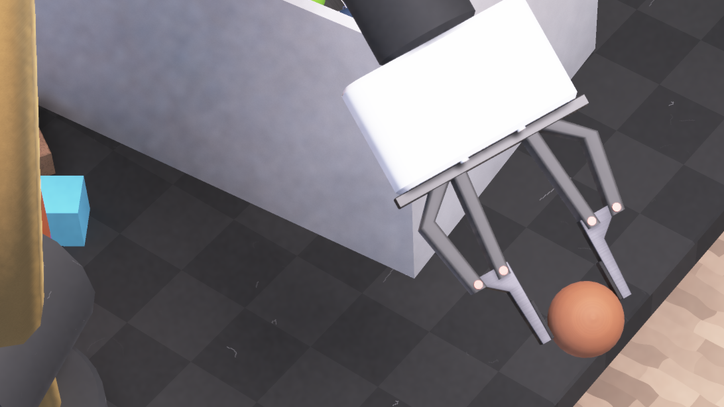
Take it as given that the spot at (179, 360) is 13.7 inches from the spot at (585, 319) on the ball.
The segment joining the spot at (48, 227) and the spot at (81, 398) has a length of 3.9 inches.
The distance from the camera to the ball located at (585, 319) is 35.9 inches.
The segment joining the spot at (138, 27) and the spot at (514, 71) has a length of 13.8 inches.
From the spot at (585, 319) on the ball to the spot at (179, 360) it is 13.7 inches.
